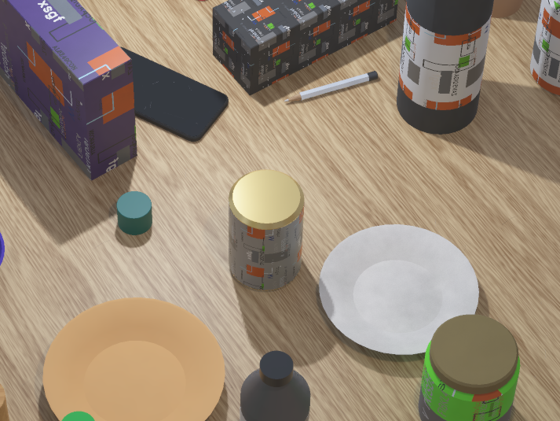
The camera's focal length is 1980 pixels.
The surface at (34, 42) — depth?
The depth is 2.01 meters.
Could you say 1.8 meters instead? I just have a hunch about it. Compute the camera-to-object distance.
It's roughly 2.01 meters from the lens.
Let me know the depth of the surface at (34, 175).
About 2.08 meters.
